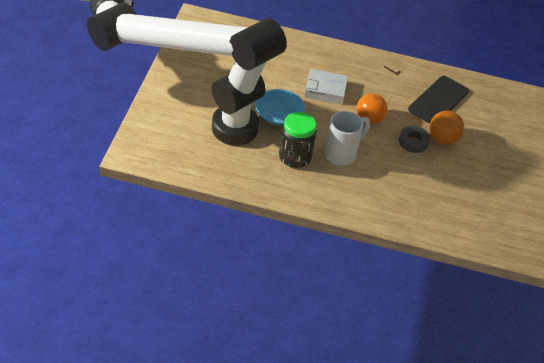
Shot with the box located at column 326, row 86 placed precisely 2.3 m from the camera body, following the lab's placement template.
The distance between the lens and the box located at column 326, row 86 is 2.3 m.
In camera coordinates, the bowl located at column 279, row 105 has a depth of 2.3 m.
